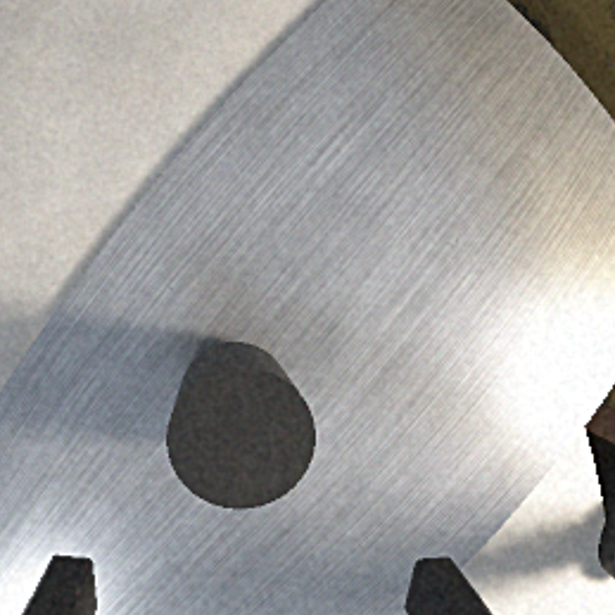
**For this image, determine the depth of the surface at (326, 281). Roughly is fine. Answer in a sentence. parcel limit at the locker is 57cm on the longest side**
That's 24cm.

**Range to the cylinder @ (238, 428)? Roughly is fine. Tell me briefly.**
About 17cm from the camera.

